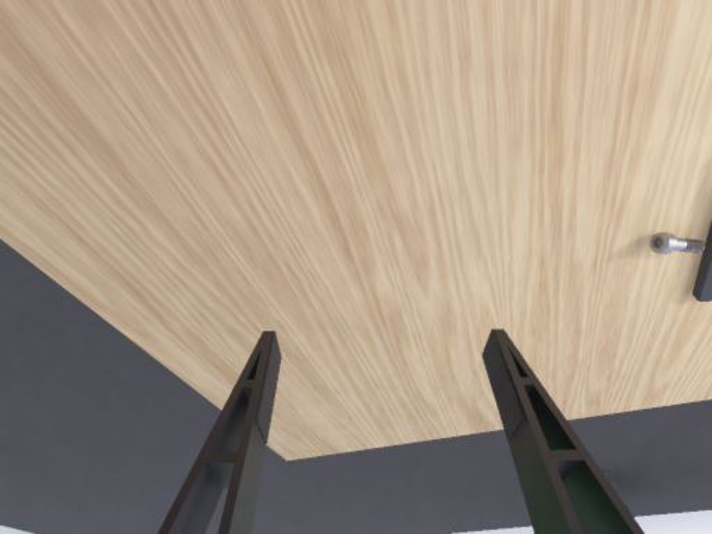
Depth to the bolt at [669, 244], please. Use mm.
258 millimetres
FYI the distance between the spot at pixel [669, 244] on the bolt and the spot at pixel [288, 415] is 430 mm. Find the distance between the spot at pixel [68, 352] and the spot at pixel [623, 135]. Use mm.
1963 millimetres
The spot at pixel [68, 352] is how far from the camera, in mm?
1556 millimetres
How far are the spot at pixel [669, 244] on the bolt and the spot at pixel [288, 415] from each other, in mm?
430 millimetres
